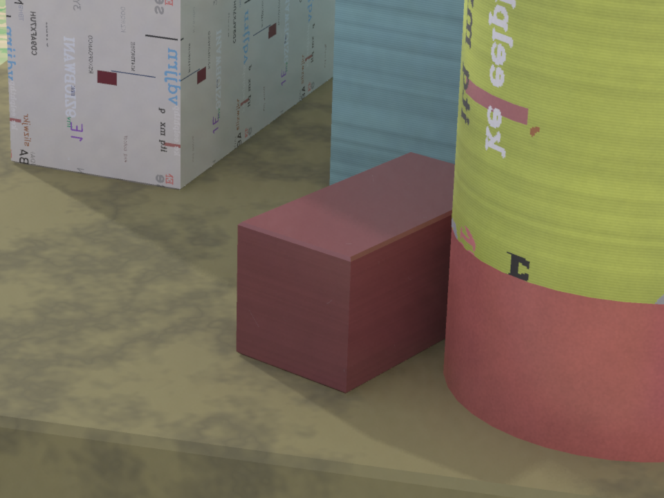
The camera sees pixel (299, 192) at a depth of 59.8 cm.
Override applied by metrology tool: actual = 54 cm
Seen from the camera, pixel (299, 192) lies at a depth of 54 cm.
